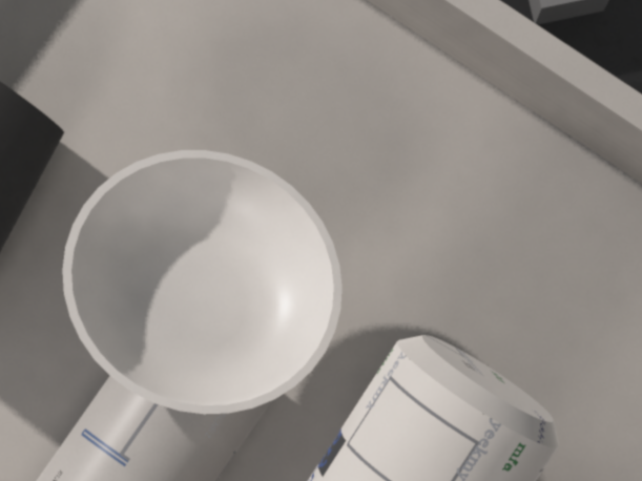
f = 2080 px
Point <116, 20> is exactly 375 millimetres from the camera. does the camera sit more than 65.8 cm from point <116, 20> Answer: no
